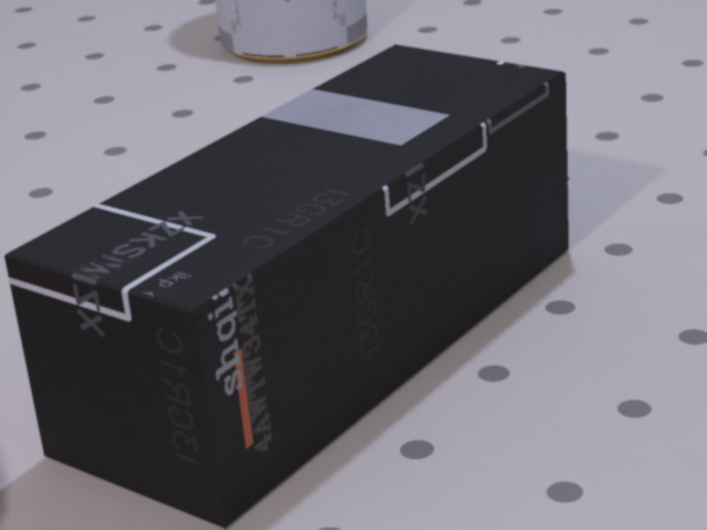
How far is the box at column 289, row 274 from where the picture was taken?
41.7 centimetres
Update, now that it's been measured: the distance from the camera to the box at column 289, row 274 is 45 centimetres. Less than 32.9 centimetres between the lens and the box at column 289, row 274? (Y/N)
N
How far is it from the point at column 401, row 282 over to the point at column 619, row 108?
25.6 centimetres
